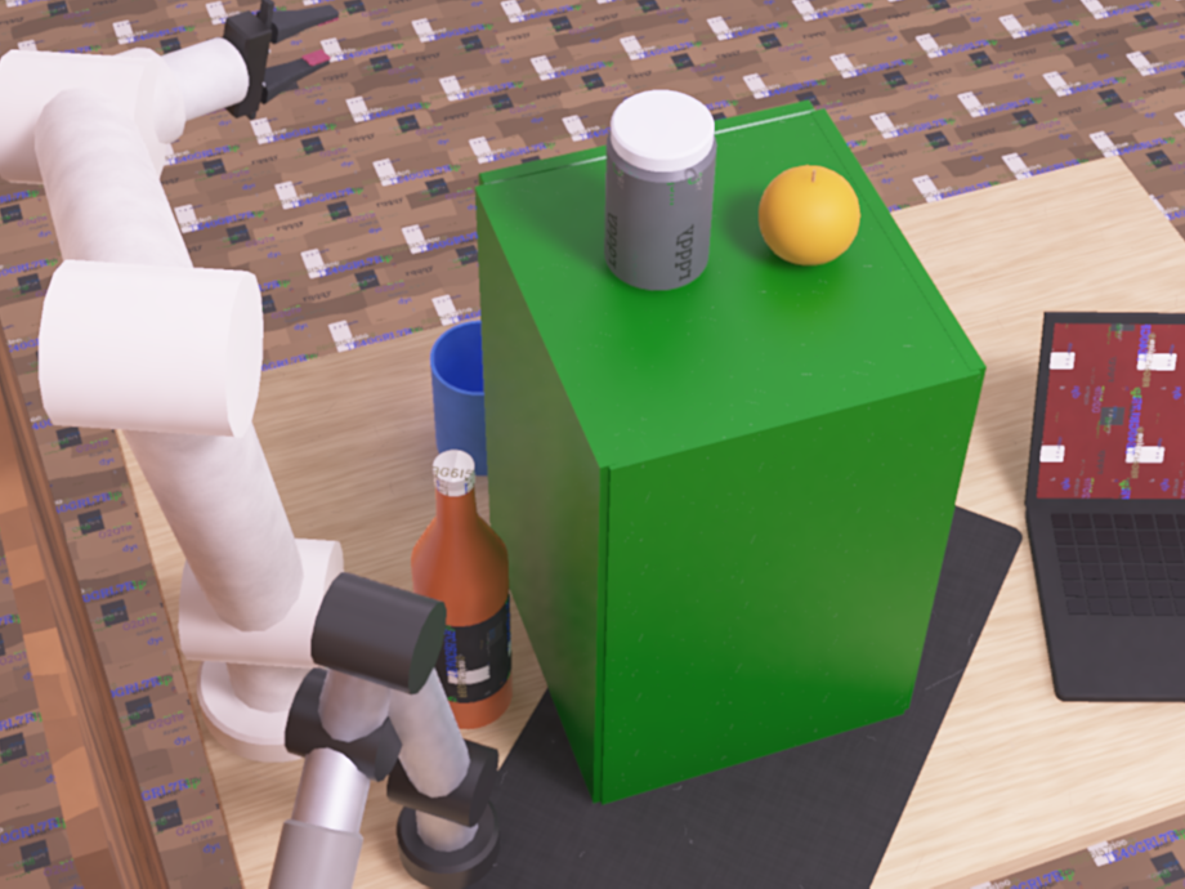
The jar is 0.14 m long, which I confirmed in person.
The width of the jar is 0.07 m.
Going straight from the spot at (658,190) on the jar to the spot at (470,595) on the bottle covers 0.38 m.
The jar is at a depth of 1.39 m.
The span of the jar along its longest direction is 0.14 m.
